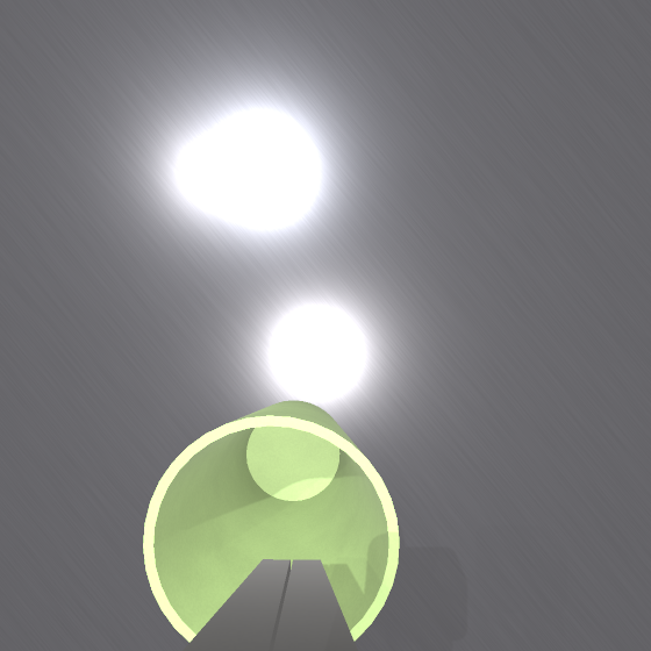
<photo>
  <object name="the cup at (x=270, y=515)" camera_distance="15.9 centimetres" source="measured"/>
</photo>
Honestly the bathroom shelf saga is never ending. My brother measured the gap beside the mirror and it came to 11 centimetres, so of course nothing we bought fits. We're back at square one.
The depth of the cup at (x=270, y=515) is 15.9 centimetres.
